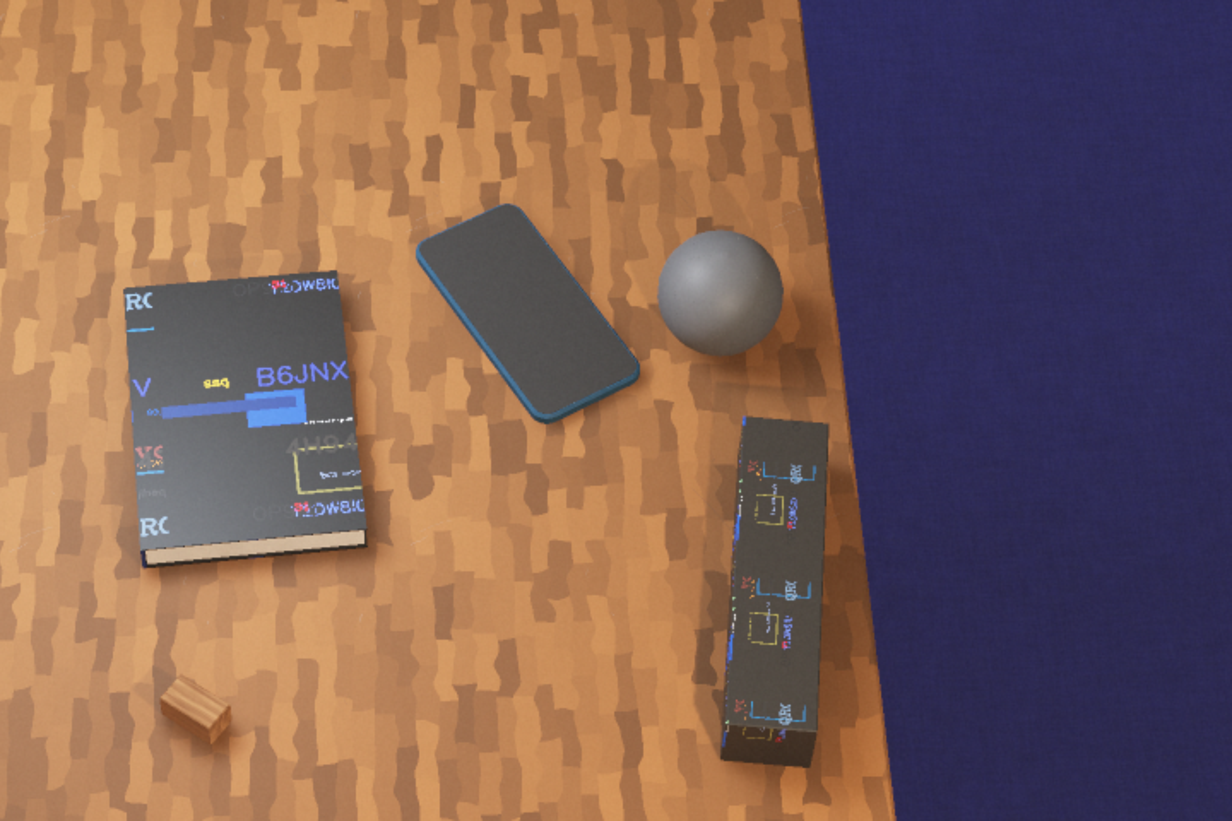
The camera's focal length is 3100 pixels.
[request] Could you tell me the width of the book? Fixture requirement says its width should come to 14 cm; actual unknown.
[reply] ~12 cm
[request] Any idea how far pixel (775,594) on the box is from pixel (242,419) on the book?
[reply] ~31 cm
